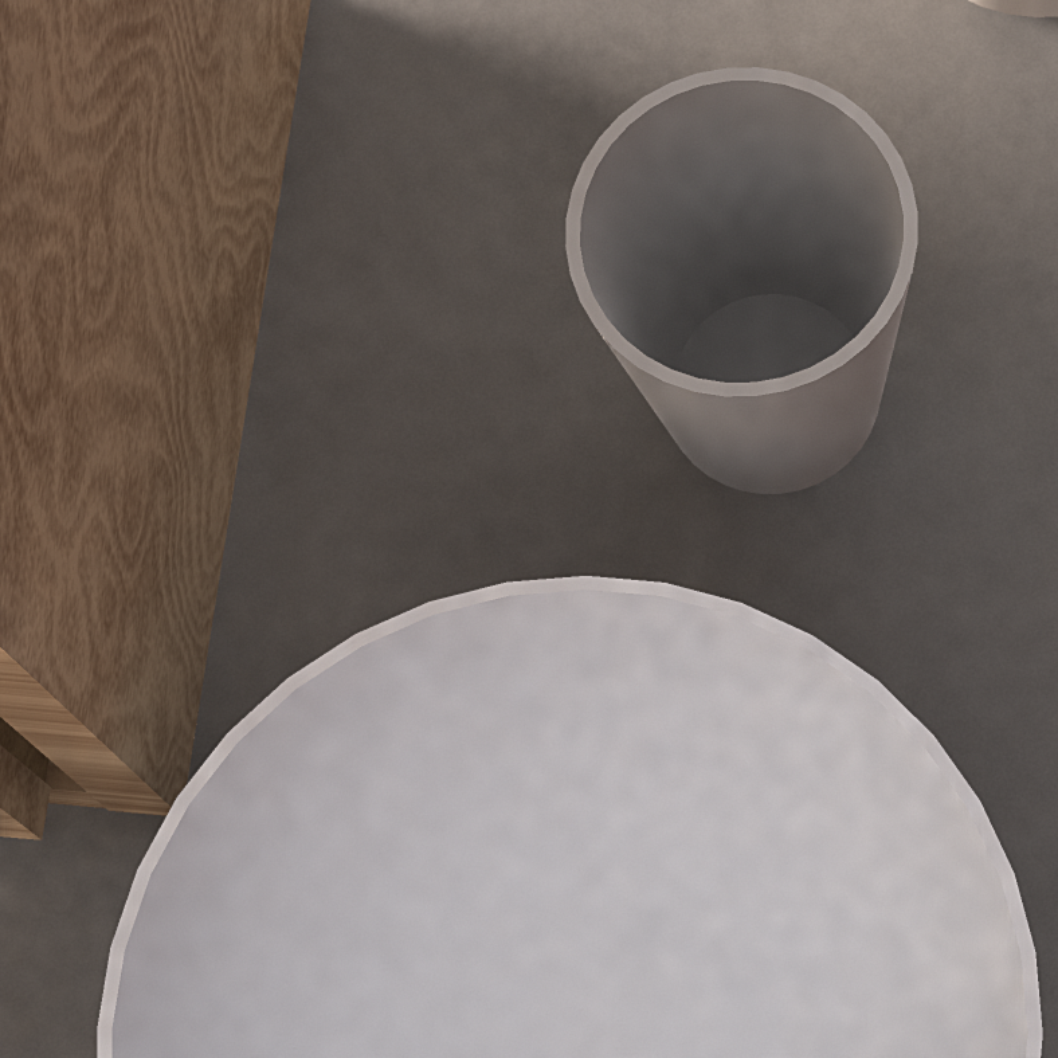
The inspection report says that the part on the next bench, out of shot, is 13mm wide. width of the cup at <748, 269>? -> 72mm.
